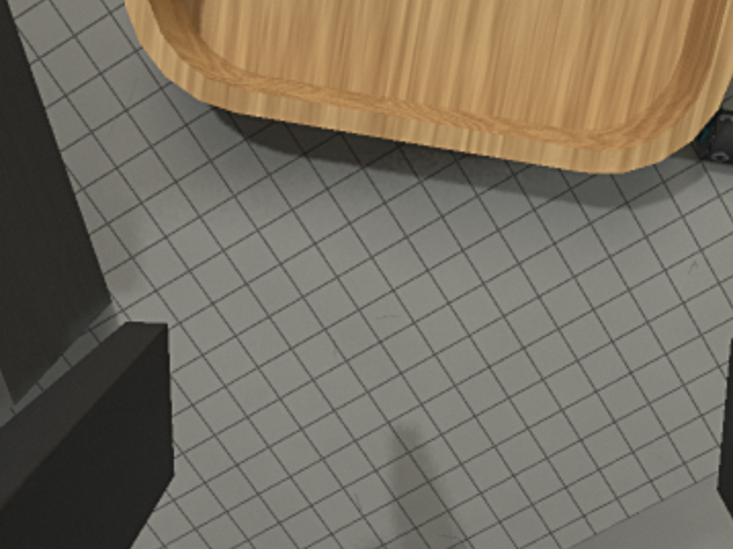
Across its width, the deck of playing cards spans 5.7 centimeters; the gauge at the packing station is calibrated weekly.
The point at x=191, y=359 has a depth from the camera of 28.3 centimeters.
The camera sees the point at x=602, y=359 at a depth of 27.4 centimeters.
